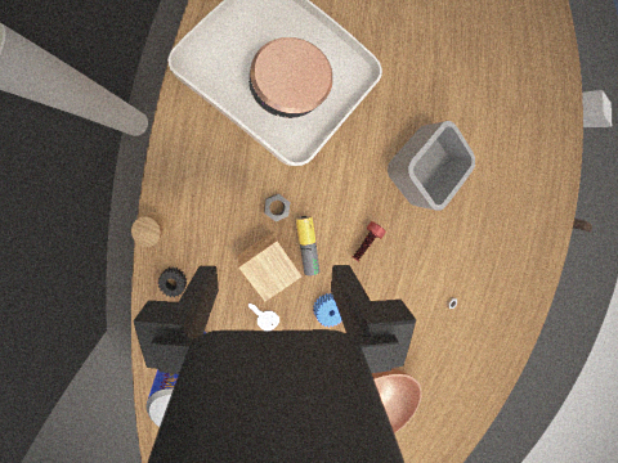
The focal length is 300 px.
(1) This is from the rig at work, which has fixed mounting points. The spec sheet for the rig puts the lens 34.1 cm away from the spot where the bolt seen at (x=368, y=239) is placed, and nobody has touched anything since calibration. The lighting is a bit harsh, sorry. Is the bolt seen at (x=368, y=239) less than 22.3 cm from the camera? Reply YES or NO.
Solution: NO
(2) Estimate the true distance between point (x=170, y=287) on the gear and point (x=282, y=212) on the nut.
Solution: 15.1 cm
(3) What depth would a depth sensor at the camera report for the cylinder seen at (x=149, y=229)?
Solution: 25.7 cm
